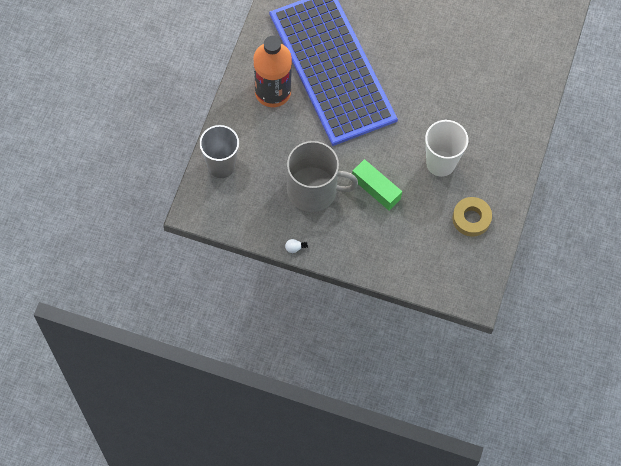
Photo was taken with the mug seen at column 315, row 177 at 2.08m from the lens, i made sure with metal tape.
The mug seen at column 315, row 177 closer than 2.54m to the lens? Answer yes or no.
yes
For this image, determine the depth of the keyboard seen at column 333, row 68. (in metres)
2.14m
